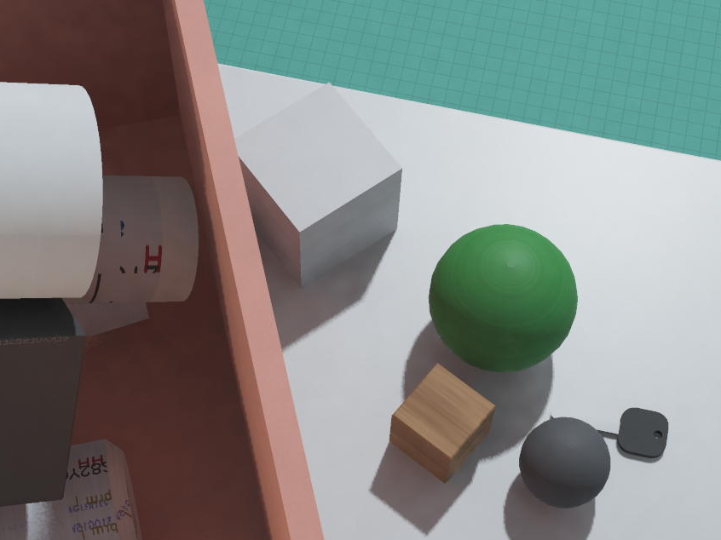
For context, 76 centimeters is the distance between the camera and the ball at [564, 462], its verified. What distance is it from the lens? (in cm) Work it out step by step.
Distance ≈ 76.0 cm (given)
Answer: 76.0 cm
